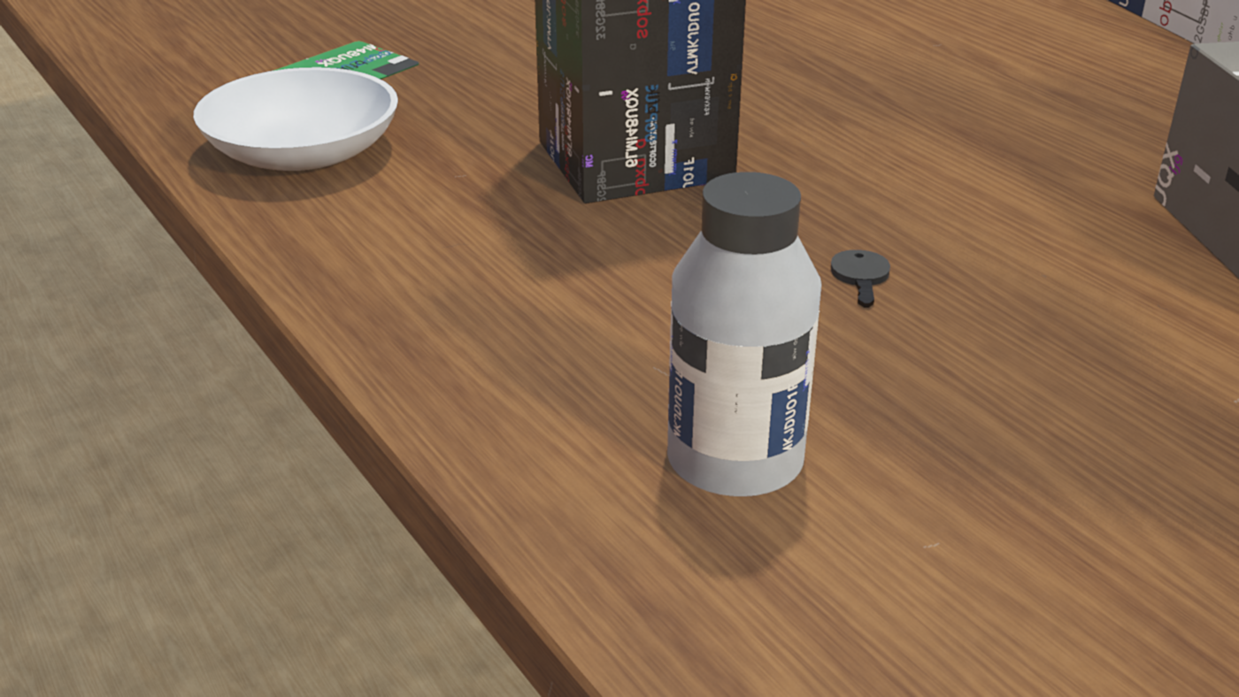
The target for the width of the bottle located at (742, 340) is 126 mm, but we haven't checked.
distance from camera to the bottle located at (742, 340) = 415 mm.
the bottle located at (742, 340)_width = 45 mm.
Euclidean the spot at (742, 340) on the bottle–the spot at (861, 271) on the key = 167 mm.
